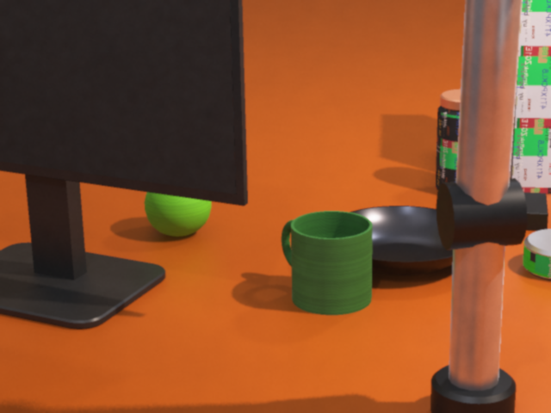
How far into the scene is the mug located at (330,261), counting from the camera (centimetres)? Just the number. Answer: 121
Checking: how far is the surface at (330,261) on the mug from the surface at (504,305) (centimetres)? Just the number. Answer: 19.8
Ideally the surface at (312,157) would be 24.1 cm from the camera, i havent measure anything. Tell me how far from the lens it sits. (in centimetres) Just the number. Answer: 176
